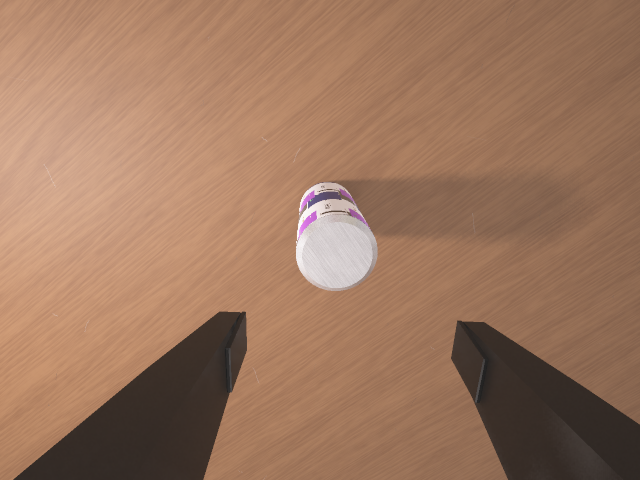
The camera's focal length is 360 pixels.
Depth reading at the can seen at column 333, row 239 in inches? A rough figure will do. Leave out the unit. 9
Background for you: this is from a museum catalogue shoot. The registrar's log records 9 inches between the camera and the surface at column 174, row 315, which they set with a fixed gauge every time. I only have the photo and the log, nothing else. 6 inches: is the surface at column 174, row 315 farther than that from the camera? yes
